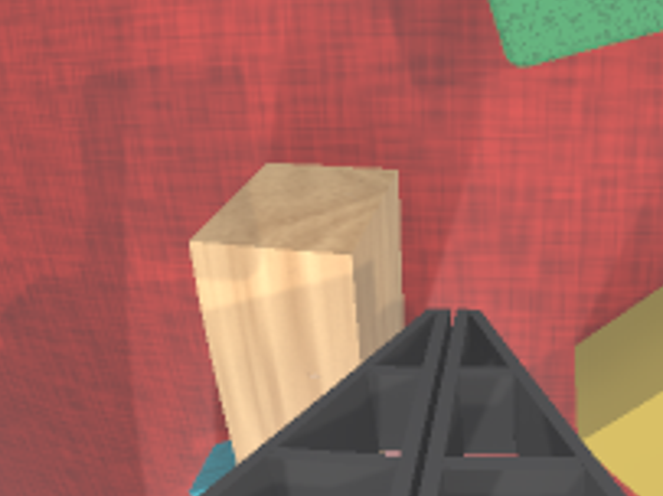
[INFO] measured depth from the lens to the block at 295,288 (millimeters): 129
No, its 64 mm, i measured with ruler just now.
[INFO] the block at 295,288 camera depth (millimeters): 64
